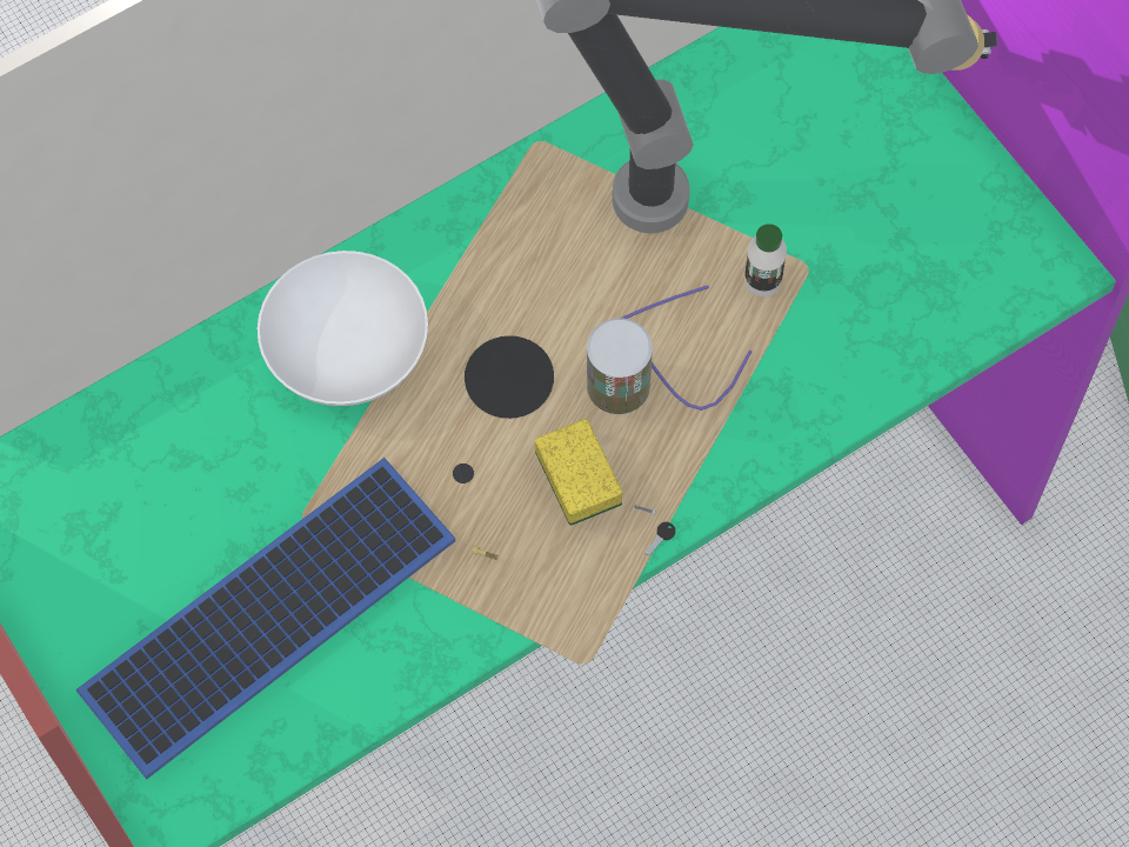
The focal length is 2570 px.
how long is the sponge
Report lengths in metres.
around 0.11 metres
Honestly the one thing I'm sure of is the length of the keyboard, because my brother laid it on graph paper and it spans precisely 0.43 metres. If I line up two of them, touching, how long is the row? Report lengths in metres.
0.86 metres
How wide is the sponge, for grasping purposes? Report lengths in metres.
around 0.07 metres
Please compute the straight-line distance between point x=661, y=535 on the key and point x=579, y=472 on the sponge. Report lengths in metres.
around 0.12 metres
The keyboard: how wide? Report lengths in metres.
around 0.13 metres
